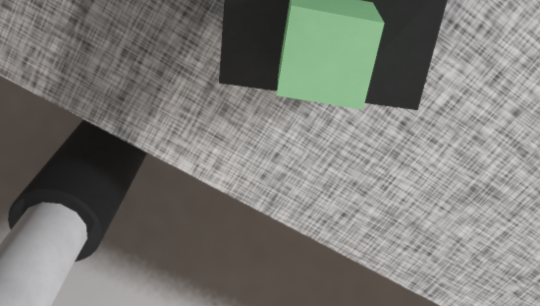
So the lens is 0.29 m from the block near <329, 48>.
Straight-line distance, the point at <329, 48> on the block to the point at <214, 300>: 0.55 m.
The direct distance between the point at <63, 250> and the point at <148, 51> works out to 0.17 m.
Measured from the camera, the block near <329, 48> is 0.29 m away.
